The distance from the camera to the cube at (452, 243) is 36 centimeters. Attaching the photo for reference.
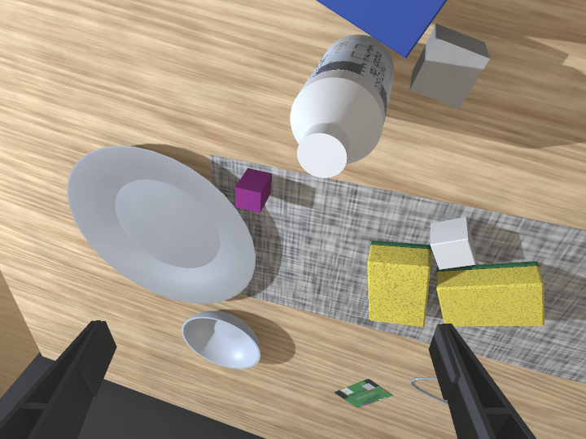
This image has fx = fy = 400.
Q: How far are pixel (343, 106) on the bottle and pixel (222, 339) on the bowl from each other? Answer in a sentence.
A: I get 48.7 centimeters.
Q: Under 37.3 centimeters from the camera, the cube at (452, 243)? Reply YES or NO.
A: YES
